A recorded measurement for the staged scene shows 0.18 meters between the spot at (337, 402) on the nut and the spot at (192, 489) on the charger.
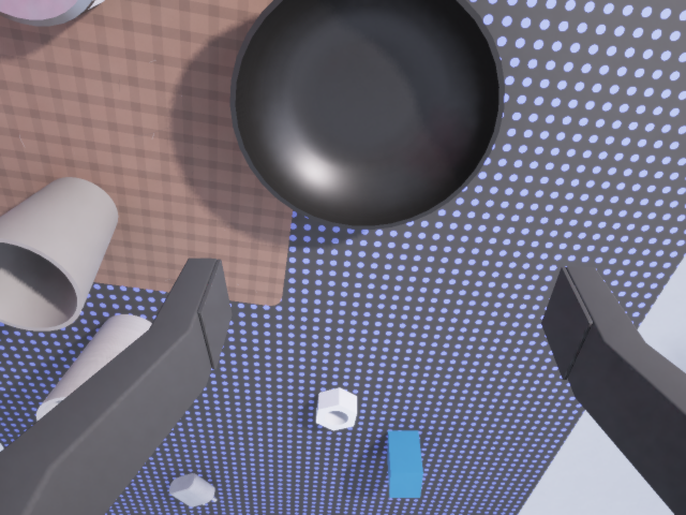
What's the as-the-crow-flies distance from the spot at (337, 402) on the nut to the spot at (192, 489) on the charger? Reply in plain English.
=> Straight line: 0.18 meters.
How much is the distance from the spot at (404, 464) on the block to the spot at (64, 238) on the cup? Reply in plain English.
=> 0.282 meters
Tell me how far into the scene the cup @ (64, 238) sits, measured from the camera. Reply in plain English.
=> The camera is 0.217 meters from the cup @ (64, 238).
